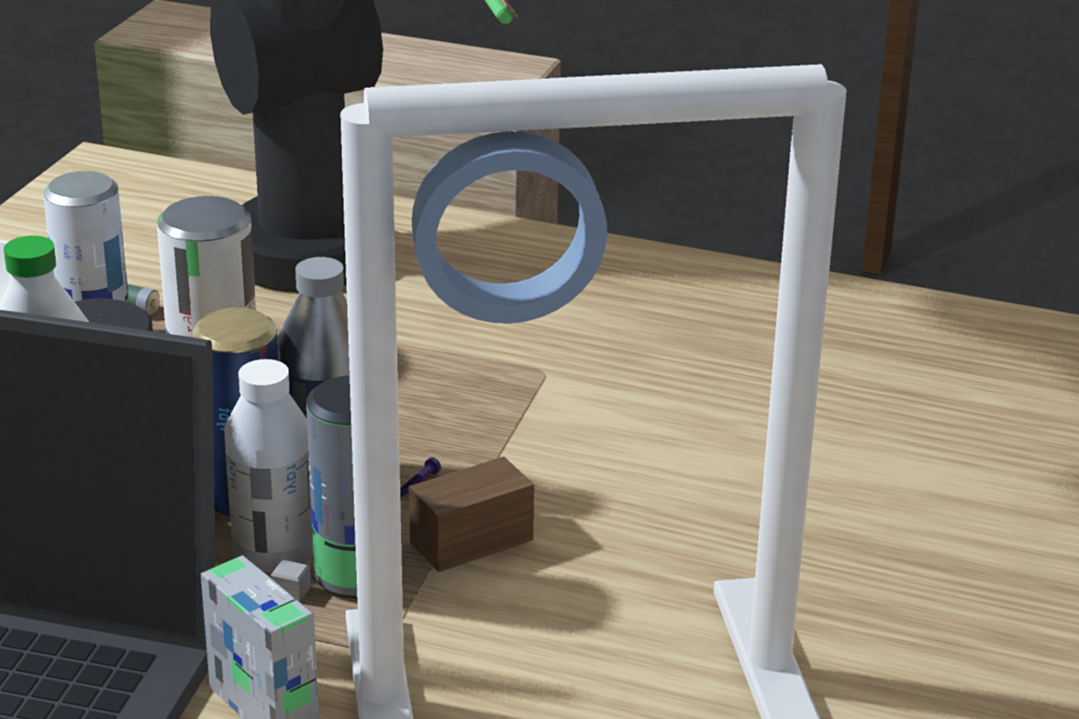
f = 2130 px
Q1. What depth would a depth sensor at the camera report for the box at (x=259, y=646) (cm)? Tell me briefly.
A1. Estimated at 117.2 centimetres.

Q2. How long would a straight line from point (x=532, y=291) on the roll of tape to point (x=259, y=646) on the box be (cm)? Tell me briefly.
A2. Roughly 25.7 centimetres in a straight line.

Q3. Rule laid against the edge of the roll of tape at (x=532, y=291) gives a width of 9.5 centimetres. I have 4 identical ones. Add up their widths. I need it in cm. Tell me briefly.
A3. Going by the figure you gave, it's 38 centimetres.

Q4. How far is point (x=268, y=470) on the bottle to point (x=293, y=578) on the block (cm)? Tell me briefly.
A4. 6.9 centimetres

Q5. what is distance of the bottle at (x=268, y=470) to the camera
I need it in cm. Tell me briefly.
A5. The depth is 130.8 centimetres.

